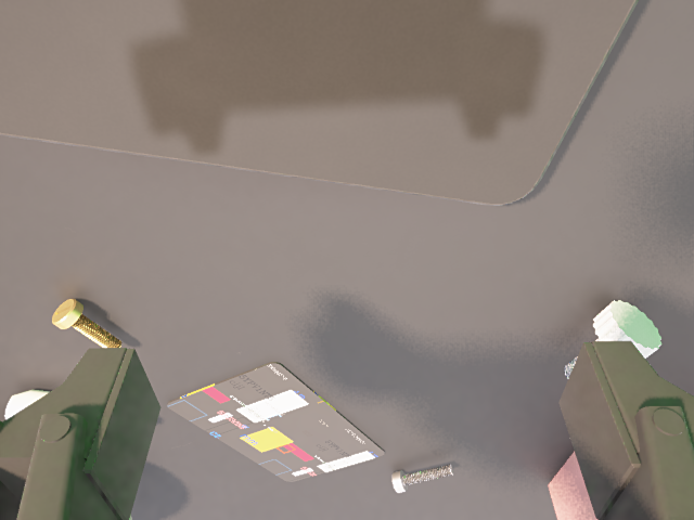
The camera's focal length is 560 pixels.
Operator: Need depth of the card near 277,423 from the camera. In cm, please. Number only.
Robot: 23.2
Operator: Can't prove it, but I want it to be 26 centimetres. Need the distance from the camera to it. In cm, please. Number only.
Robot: 23.2
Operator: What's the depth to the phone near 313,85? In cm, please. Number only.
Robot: 11.9
